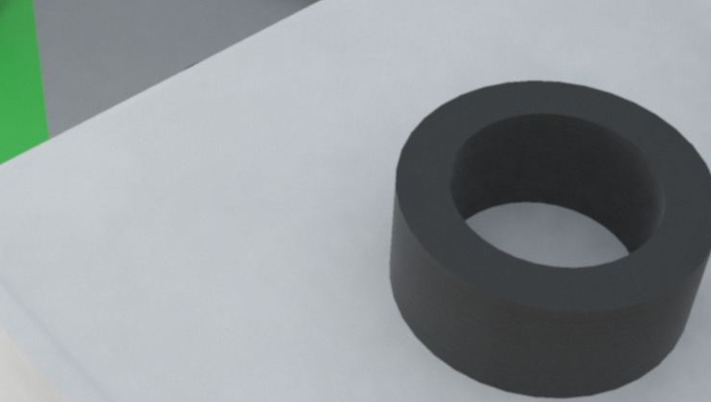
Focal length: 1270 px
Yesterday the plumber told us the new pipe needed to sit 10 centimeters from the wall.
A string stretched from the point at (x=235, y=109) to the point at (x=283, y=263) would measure 9 centimeters.
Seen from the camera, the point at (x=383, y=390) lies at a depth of 44 centimeters.
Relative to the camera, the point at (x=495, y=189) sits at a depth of 50 centimeters.
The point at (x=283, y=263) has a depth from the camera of 48 centimeters.
